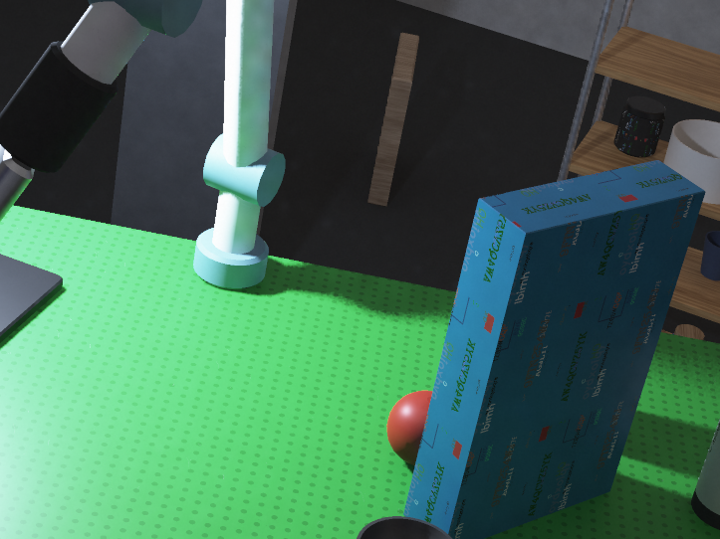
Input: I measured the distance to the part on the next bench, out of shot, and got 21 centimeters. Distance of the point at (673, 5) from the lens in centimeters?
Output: 462 centimeters
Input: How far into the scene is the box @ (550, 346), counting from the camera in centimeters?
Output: 130 centimeters
